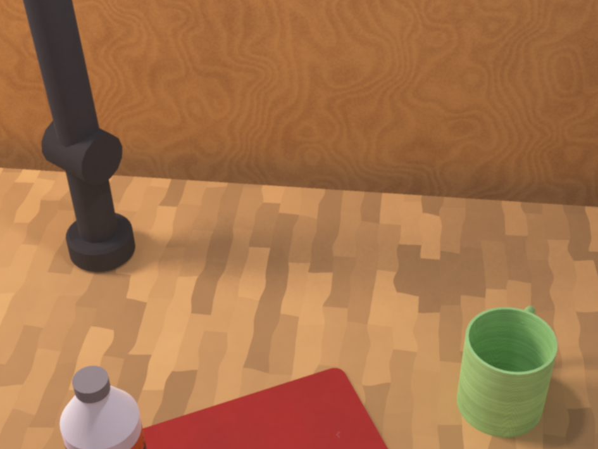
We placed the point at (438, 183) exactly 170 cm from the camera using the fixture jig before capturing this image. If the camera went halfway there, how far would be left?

85 cm

